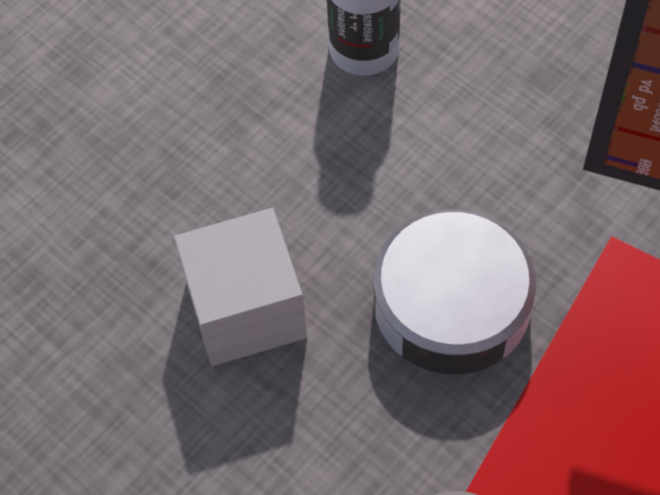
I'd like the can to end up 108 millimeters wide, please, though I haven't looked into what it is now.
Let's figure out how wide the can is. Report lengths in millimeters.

Around 84 millimeters across.

